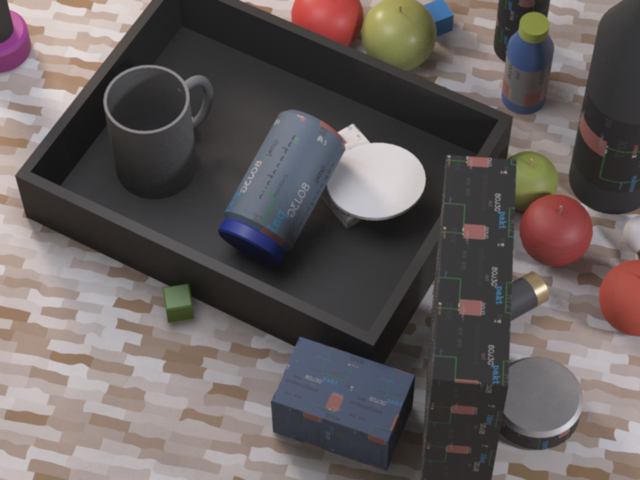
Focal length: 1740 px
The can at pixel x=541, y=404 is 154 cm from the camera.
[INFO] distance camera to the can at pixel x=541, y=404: 154 cm.
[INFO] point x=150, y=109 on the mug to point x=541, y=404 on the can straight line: 48 cm.
